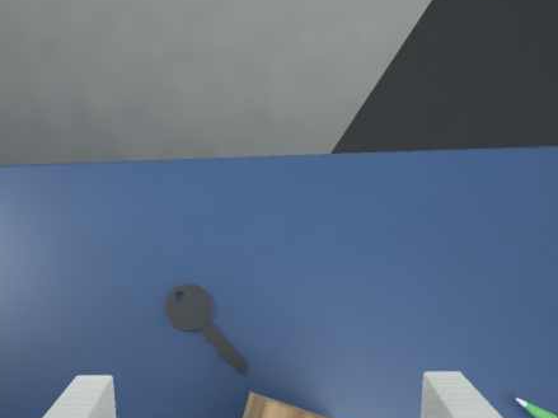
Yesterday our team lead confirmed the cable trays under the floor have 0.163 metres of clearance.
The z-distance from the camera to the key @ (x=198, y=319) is 0.186 metres.
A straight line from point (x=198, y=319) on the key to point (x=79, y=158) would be 0.549 metres long.
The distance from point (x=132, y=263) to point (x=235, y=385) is 0.067 metres.
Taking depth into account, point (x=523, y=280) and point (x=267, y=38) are 0.338 metres apart.
